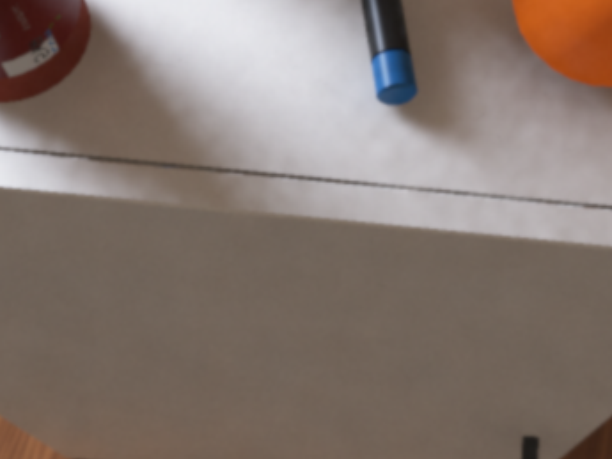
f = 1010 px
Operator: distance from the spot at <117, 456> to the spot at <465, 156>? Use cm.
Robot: 61.8
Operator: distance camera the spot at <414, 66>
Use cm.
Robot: 34.2
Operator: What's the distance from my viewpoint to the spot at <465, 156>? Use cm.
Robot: 32.9
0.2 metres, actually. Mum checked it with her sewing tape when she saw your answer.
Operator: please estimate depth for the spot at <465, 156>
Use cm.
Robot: 20
